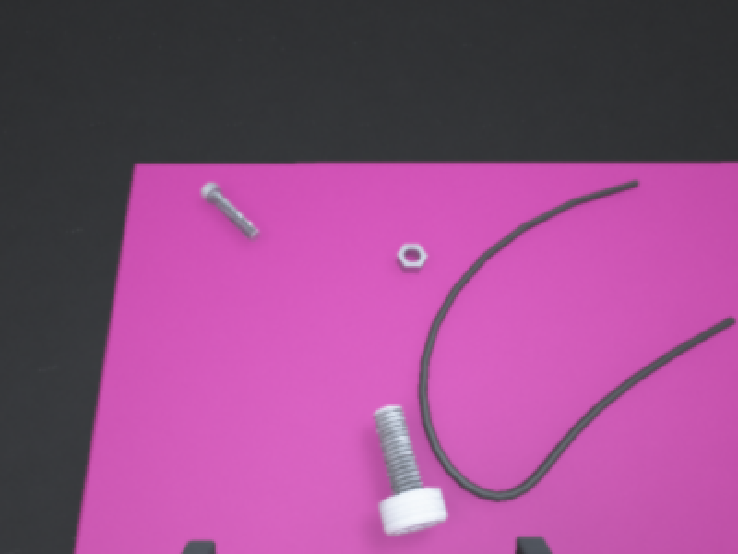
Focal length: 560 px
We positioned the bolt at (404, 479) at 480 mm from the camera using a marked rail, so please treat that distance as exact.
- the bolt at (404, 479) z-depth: 480 mm.
